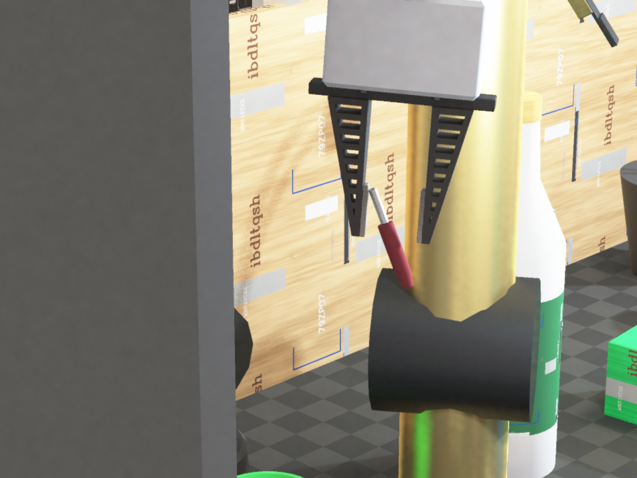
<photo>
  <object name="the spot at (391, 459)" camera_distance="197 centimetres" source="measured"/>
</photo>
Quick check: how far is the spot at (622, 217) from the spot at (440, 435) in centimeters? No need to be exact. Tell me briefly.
Straight line: 177 centimetres.
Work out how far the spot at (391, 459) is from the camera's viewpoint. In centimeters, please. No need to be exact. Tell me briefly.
197 centimetres, going by the figure you gave.
